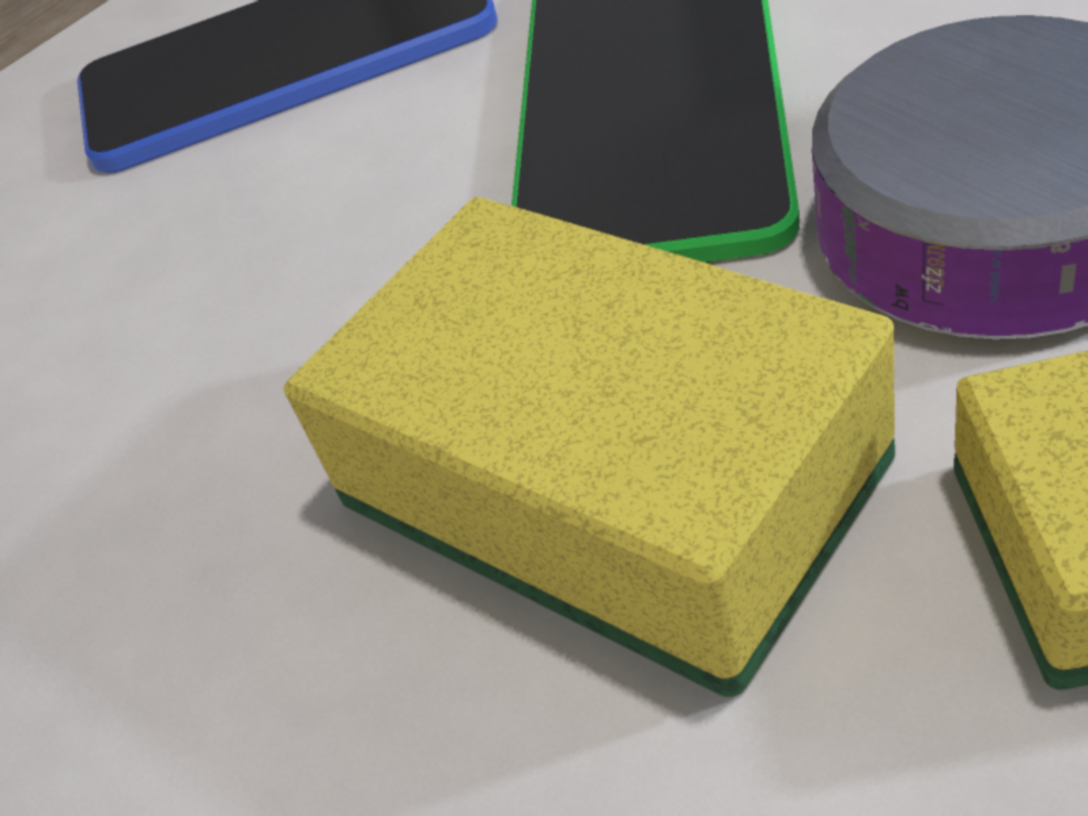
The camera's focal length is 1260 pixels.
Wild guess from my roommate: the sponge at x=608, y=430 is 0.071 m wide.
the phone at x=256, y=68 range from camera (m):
0.423
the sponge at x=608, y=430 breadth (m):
0.077
